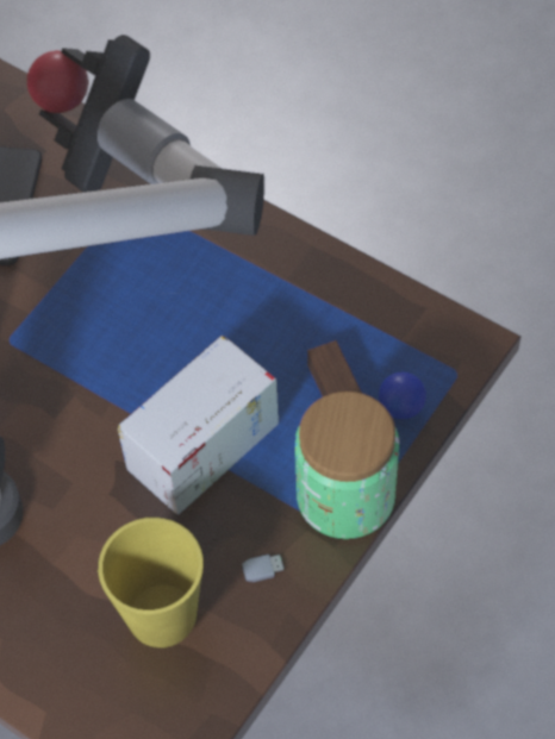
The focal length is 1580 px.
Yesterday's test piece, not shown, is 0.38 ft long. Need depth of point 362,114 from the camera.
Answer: 8.1 ft
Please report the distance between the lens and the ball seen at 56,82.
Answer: 4.7 ft
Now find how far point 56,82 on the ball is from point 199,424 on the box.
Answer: 1.1 ft
